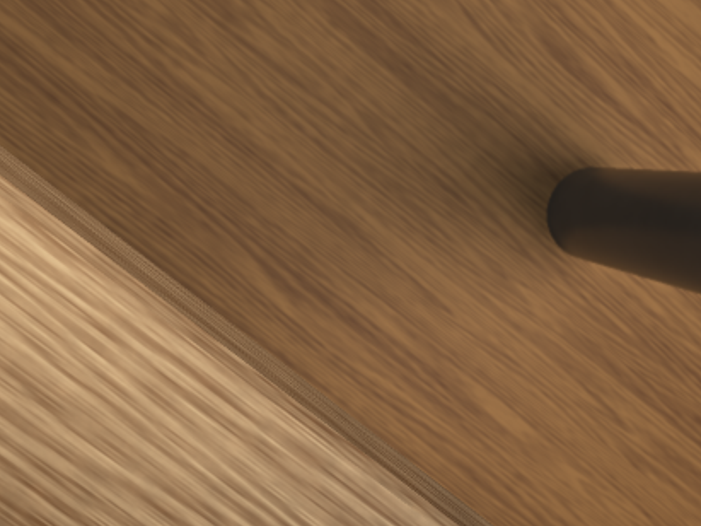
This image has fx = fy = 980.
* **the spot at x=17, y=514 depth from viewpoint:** 5.5 inches.
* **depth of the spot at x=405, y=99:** 36.3 inches.
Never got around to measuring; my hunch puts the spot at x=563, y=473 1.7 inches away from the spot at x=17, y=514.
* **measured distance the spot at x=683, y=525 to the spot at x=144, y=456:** 38.5 inches.
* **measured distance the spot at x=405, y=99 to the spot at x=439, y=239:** 5.3 inches.
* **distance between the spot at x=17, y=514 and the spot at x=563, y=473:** 35.6 inches.
